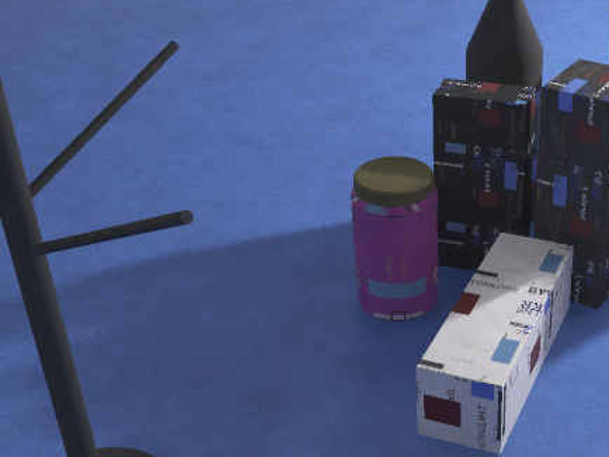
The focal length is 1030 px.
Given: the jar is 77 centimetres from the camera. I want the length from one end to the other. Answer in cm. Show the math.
Depth ≈ 77.0 cm (from the question)
Opposite edges: (393, 156), (396, 320)
Size in the image = √((396 - 393)² + (320 - 156)²) = 164 px
Real size = depth × size in the image / focal length = 77.0 × 164 / 1030 = 12.3 cm
